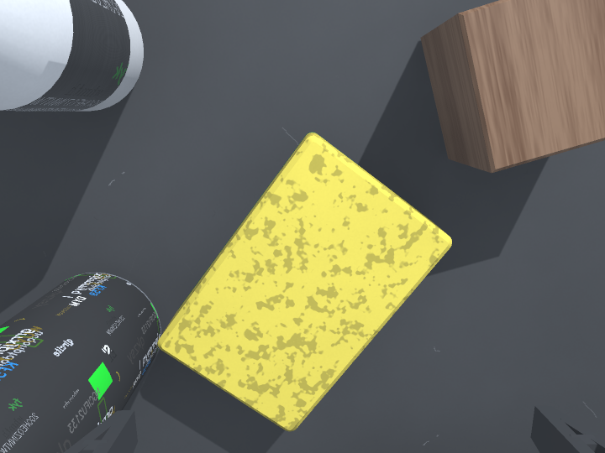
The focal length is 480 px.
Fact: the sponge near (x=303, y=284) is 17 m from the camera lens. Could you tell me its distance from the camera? I think there's been a mix-up: it looks like 17.4cm, not 17 m.
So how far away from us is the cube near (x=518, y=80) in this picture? 14.4cm
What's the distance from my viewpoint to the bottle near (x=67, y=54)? 13.2cm
